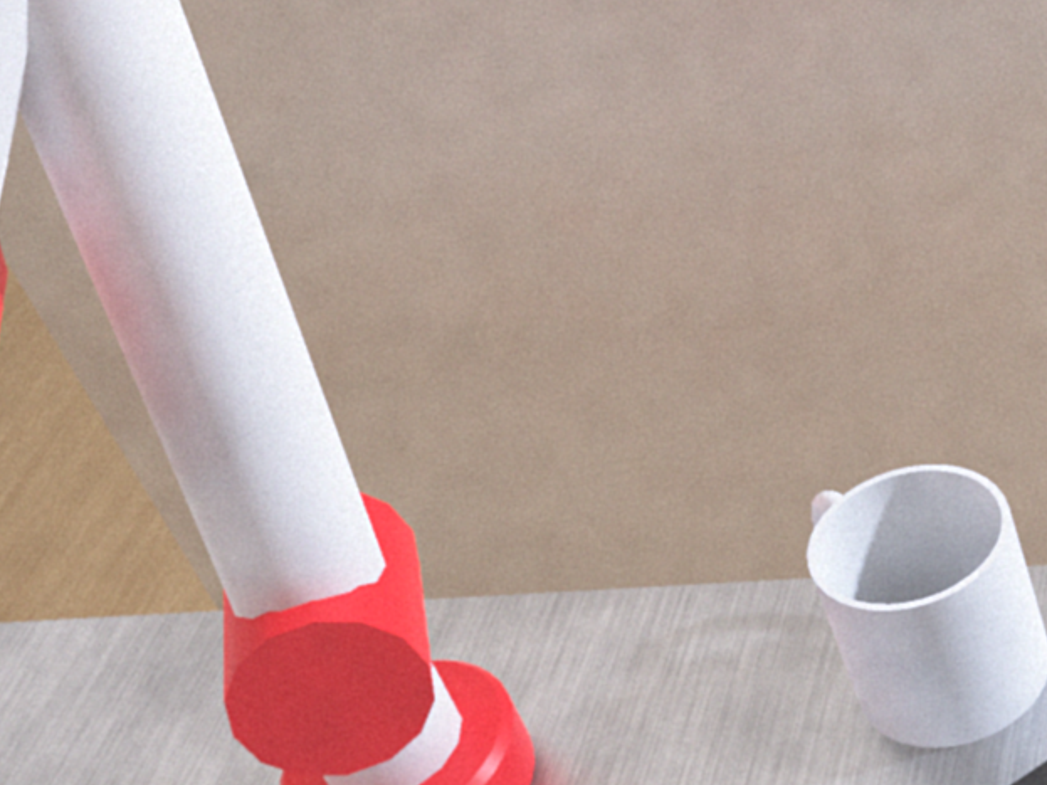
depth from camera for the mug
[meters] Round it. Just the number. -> 0.88
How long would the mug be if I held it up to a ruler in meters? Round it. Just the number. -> 0.12
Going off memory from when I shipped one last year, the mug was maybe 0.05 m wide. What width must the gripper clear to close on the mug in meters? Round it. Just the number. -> 0.08
